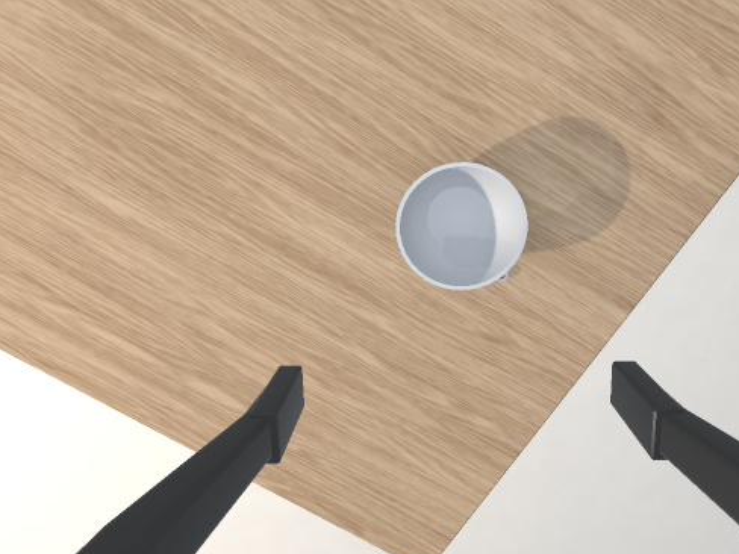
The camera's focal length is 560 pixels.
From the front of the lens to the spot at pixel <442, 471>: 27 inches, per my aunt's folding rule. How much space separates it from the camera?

The spot at pixel <442, 471> is at a depth of 27 inches.

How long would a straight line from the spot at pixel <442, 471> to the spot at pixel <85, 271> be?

The direct distance between the spot at pixel <442, 471> and the spot at pixel <85, 271> works out to 19 inches.

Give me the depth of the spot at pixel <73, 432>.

Seen from the camera, the spot at pixel <73, 432> lies at a depth of 77 inches.

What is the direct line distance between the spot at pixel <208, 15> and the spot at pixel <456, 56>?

Measured in 3D, the distance from the spot at pixel <208, 15> to the spot at pixel <456, 56> is 10 inches.

